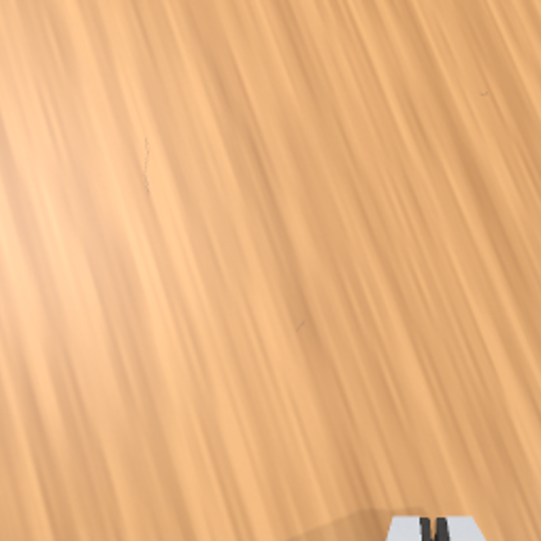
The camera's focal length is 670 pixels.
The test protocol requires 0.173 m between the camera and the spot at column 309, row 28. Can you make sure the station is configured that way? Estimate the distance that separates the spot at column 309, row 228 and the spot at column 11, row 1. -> 0.073 m
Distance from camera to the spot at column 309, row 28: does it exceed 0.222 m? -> no
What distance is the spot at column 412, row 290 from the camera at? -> 0.126 m
